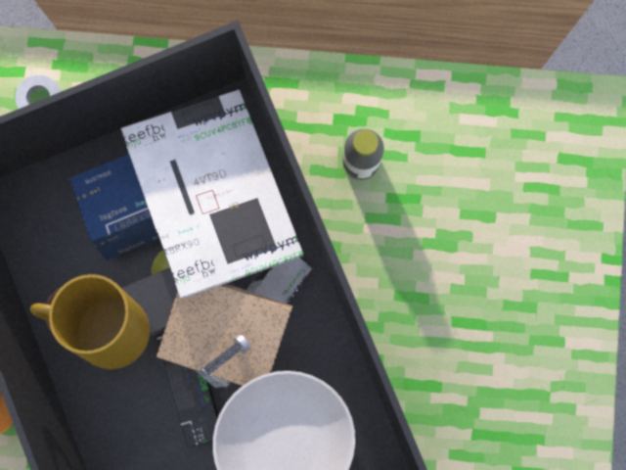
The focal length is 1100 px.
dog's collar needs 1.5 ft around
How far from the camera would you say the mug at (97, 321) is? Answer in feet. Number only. 4.3
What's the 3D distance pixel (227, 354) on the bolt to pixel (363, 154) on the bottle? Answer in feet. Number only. 1
